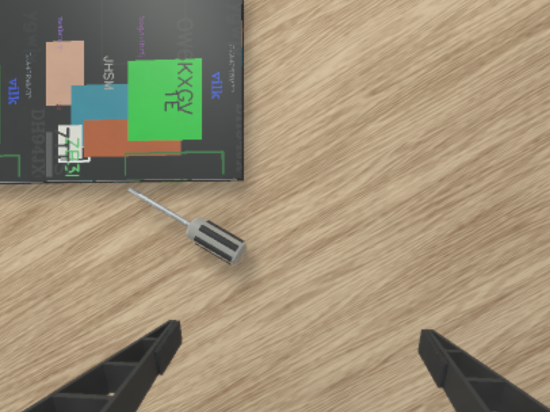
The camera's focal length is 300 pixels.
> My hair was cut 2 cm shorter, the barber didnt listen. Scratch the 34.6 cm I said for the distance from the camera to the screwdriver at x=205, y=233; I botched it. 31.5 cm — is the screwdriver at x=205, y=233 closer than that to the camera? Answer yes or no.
Yes
